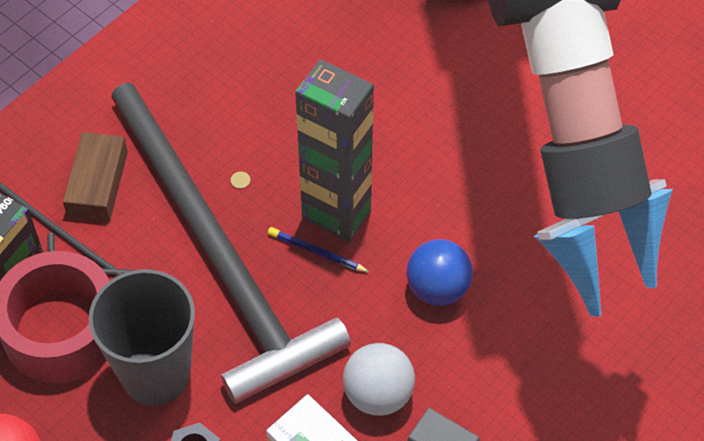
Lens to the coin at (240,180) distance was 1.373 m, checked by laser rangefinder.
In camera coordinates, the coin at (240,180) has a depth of 1.373 m.
